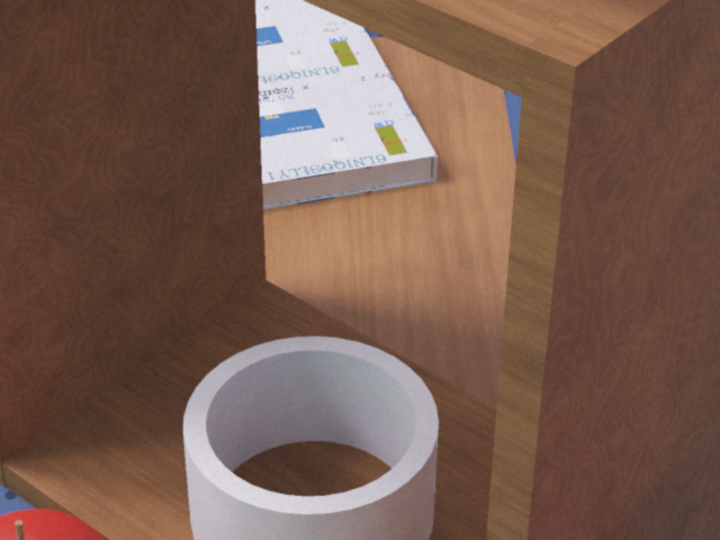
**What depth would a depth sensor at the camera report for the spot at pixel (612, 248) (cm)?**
40.9

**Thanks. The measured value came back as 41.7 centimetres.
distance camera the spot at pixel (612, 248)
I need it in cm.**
41.7

